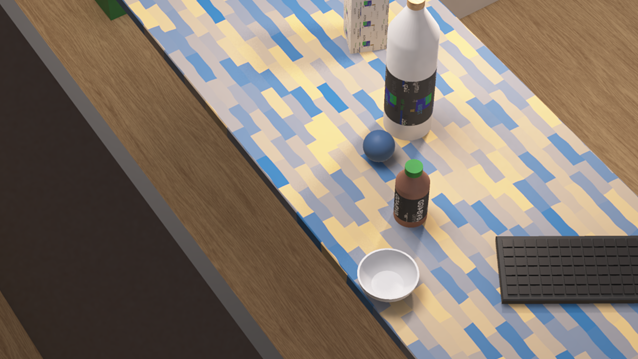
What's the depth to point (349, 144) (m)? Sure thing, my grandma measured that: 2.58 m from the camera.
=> 2.58 m
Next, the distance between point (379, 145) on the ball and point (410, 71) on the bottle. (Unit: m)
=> 0.15 m
